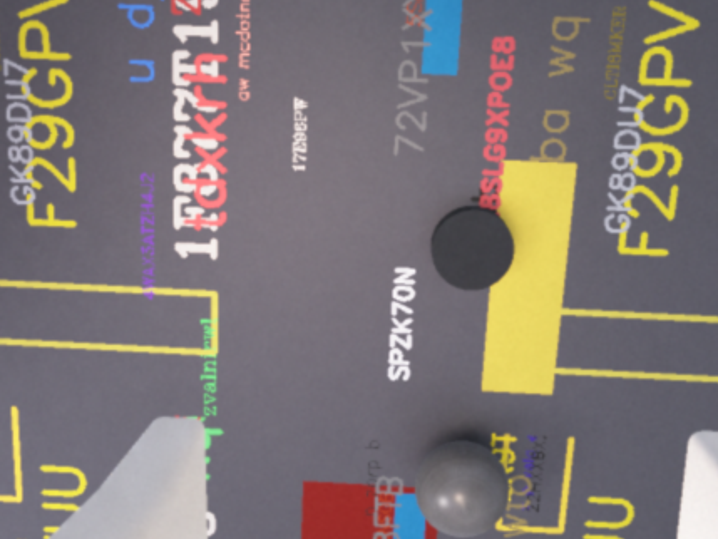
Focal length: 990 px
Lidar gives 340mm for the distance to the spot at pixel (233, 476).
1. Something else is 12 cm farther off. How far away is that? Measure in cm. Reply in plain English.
It works out to 46 cm.
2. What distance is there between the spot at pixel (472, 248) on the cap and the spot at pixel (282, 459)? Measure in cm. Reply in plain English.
I get 9.9 cm.
